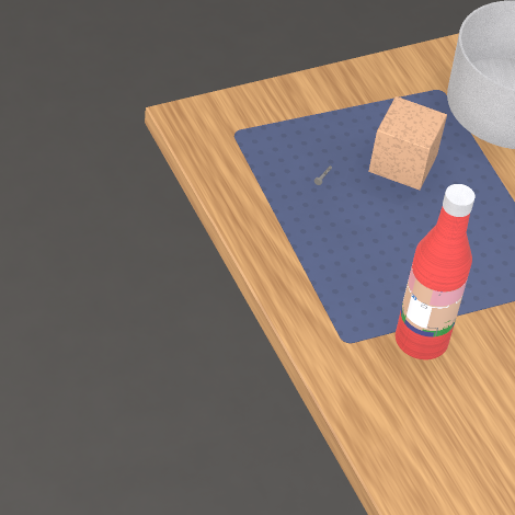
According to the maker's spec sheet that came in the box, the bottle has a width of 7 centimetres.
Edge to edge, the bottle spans 7 centimetres.
